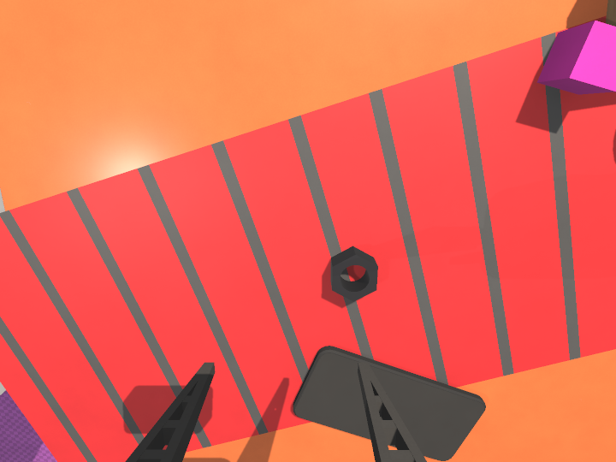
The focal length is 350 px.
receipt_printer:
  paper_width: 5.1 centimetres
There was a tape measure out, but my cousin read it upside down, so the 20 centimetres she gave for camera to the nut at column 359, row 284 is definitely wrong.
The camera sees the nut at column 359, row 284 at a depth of 26 centimetres.
